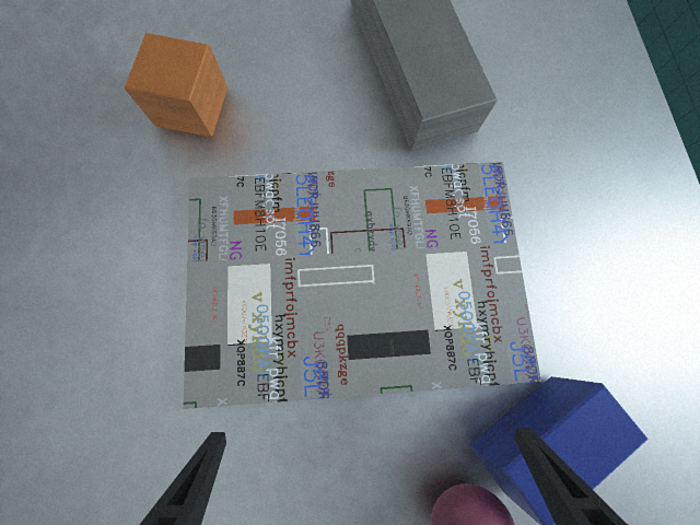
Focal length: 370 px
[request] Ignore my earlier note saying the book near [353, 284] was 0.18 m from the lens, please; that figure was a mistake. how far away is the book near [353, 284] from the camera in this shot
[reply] ~0.228 m
